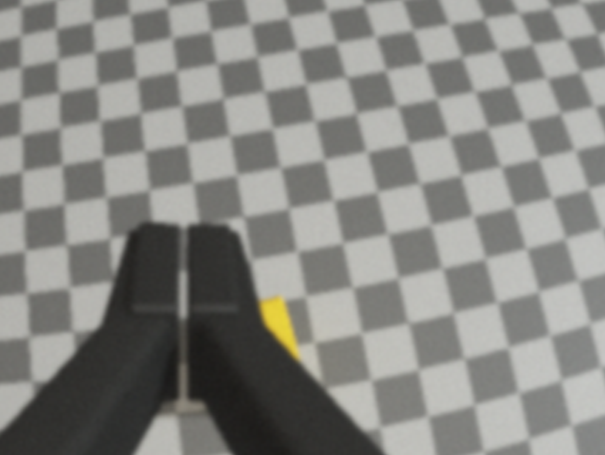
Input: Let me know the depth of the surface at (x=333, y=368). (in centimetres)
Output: 20.7 cm.
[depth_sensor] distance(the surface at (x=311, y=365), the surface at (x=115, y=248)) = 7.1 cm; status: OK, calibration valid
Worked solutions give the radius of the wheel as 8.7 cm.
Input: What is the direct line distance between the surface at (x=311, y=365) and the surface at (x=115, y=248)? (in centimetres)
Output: 7.1 cm.
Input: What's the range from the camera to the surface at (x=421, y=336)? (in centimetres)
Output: 20.9 cm.
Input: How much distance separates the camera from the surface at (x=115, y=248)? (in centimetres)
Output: 21.6 cm.
